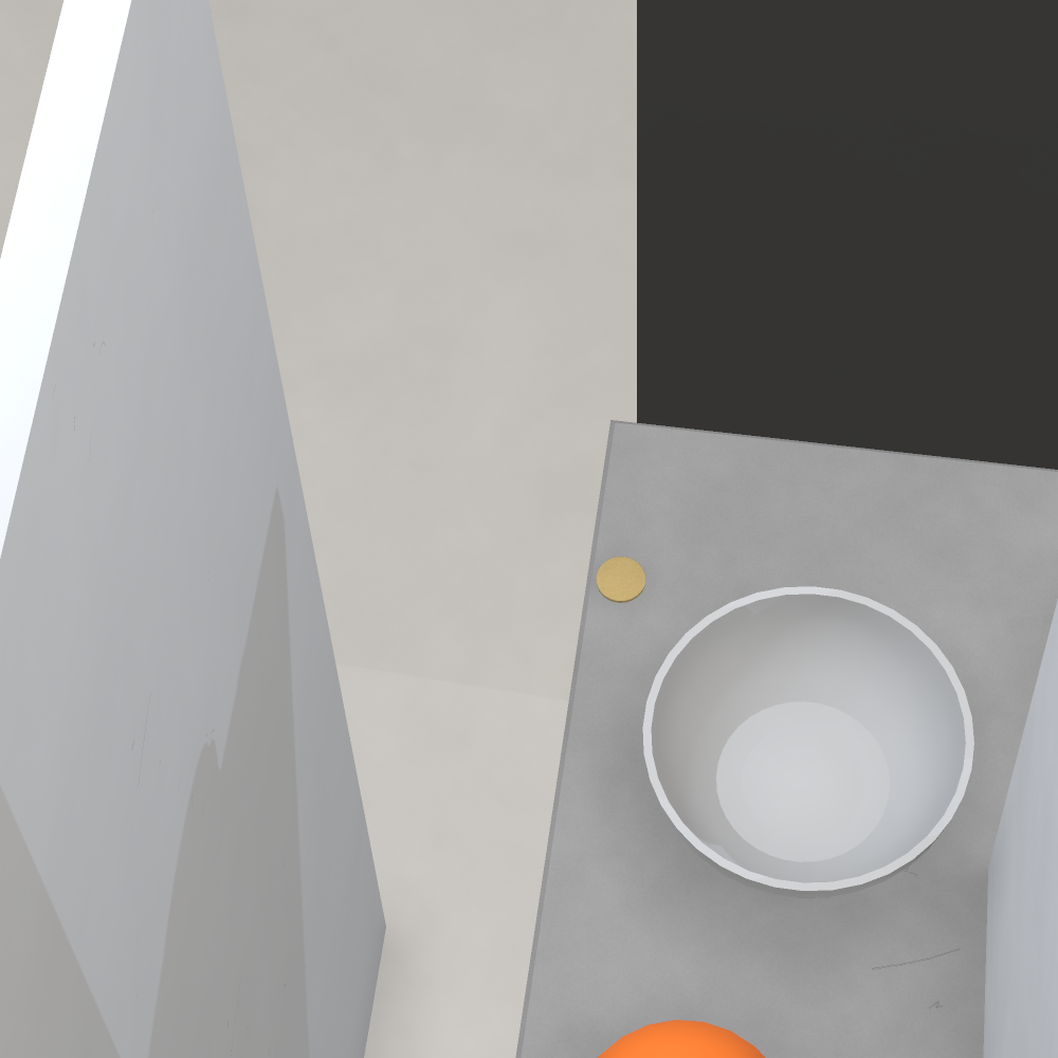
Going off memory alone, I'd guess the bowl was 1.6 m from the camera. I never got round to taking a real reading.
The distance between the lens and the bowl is 1.25 m.
